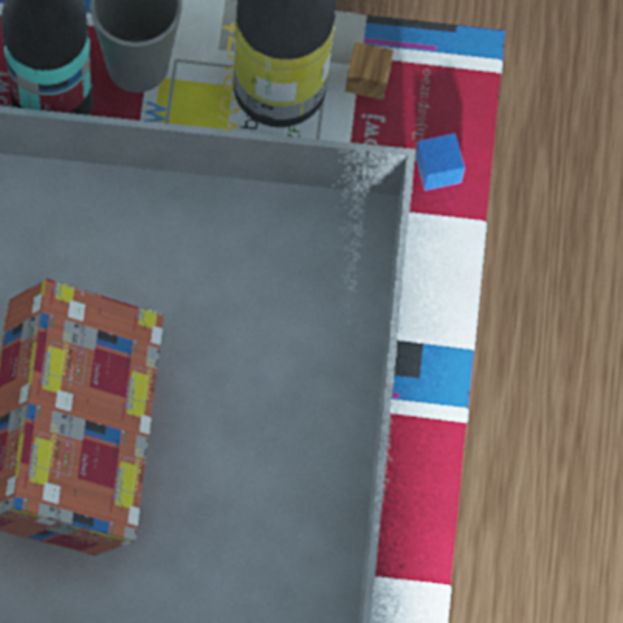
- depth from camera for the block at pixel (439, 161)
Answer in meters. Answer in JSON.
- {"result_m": 1.93}
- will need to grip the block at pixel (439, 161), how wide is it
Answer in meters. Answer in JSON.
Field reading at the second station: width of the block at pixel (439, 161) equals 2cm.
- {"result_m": 0.02}
